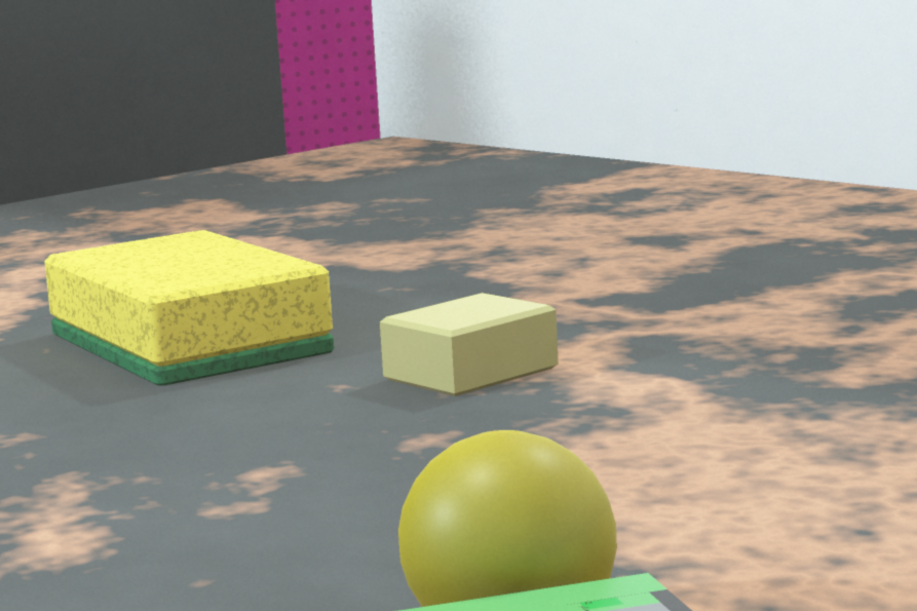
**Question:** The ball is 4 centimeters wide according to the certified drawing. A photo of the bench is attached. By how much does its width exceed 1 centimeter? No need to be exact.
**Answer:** 3 centimeters

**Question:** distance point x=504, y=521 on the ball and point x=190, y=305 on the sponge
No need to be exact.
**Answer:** 26 centimeters

